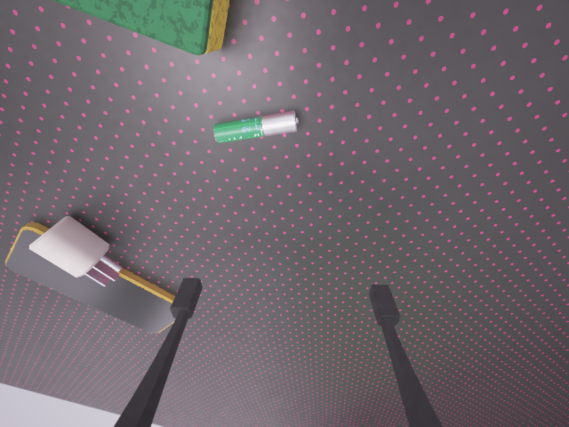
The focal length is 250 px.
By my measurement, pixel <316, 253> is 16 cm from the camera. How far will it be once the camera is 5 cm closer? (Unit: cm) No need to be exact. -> 11
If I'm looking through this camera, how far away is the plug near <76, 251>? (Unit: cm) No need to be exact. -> 14
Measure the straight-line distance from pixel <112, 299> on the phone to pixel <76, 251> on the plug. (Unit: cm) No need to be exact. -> 6
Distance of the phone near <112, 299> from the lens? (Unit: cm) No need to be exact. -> 19
